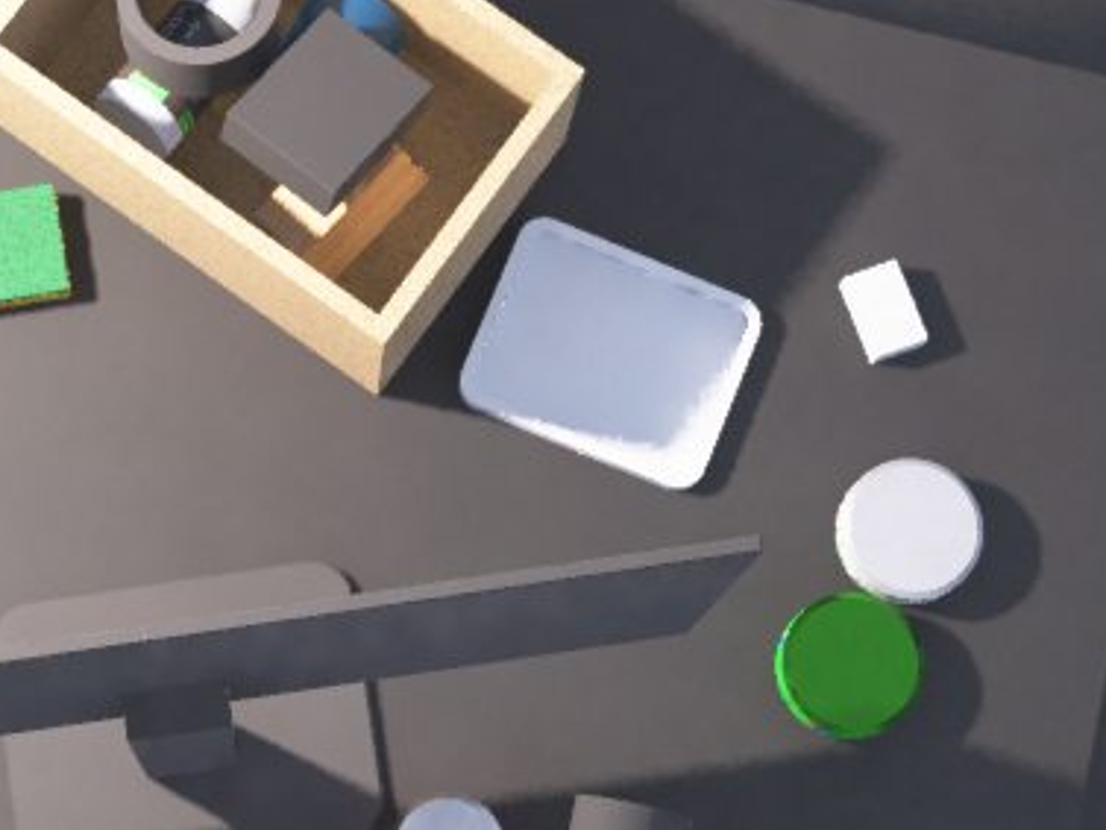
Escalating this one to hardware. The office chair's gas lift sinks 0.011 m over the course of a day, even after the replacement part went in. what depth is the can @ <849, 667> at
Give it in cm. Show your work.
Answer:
Actual span ~ 8.6 cm
Endpoints: (778, 665), (922, 665)
Apparent span = 922 - 778 = 144 px
Focal length ~ 3650 px
Distance = focal length * actual span / apparent span = 3650 * 8.6 / 144 = 218.0 cm
